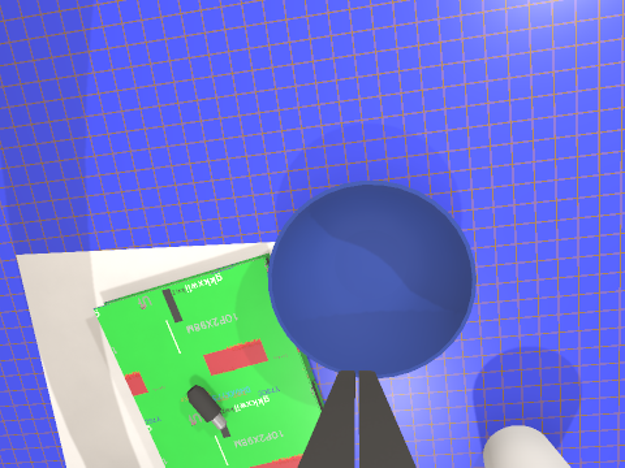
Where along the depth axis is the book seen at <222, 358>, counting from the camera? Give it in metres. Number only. 0.376
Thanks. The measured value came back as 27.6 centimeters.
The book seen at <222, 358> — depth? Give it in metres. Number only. 0.276
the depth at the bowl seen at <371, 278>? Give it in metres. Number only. 0.258
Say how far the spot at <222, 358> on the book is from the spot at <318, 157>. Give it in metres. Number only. 0.146
